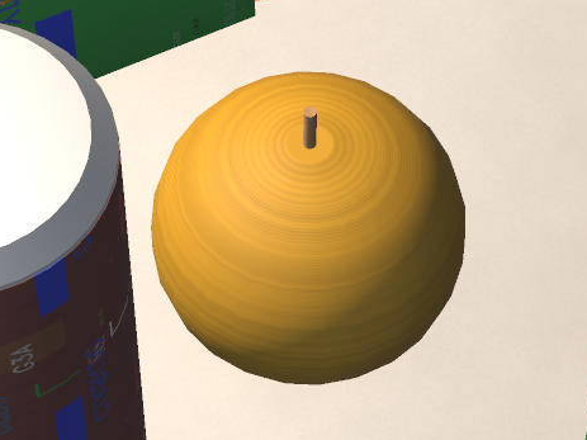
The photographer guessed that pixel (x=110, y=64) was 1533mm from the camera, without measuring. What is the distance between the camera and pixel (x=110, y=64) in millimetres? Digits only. 583
